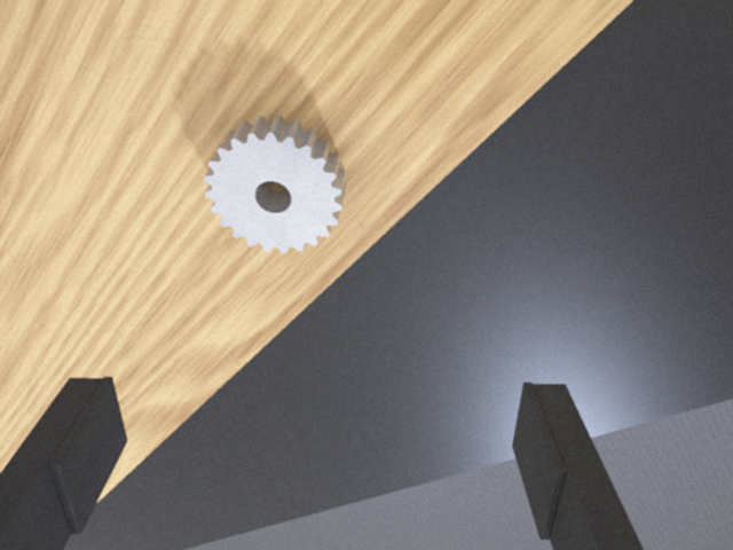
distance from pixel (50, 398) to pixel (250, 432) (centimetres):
11
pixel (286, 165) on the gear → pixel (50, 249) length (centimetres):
13
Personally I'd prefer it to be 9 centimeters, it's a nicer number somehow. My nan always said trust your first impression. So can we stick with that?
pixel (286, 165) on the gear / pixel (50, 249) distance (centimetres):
13
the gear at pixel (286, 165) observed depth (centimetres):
20
